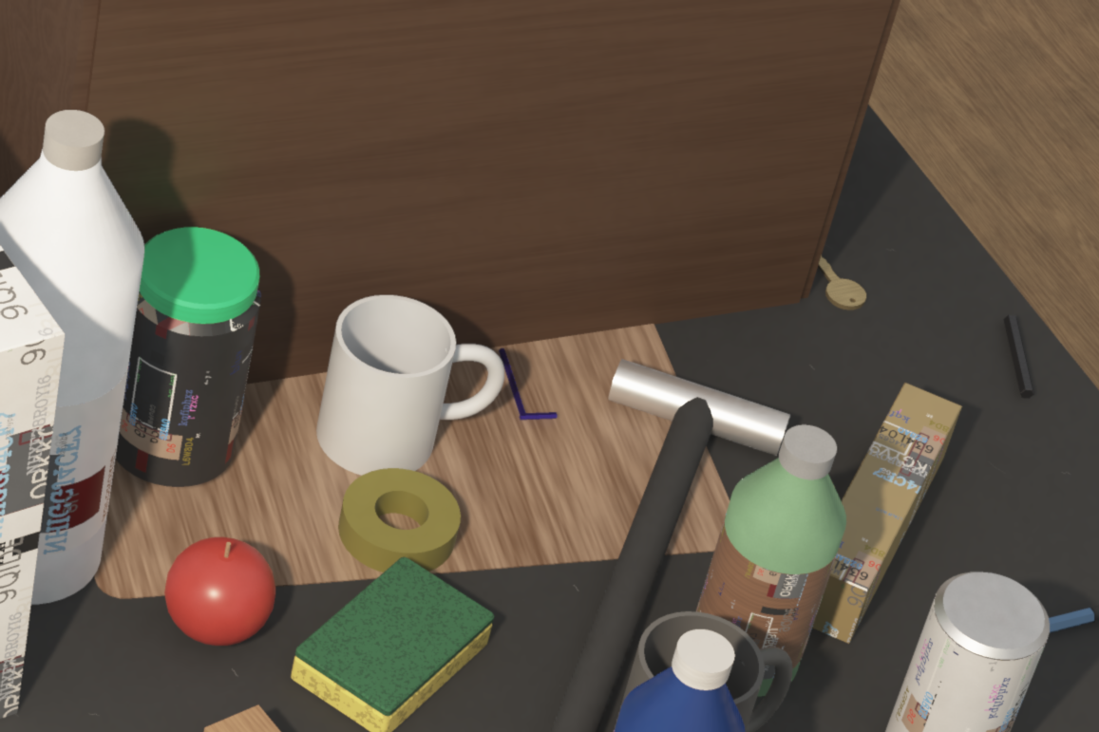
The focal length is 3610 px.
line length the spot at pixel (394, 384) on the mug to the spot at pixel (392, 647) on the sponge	0.5 ft
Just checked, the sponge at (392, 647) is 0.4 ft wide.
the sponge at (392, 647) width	0.4 ft
